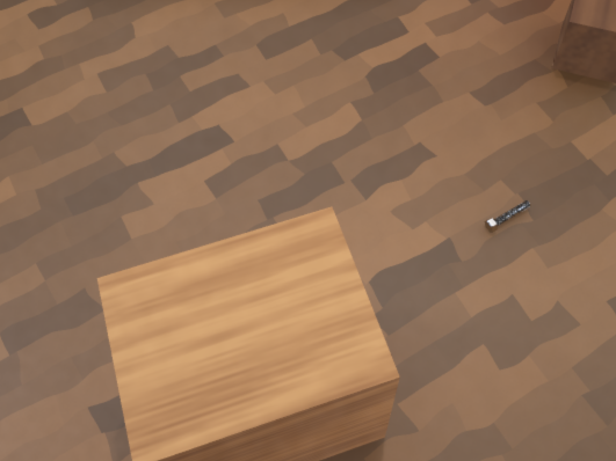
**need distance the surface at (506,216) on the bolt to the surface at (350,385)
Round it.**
~5 inches

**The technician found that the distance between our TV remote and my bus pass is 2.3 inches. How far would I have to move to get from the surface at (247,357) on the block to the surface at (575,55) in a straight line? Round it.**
They're about 8 inches apart.

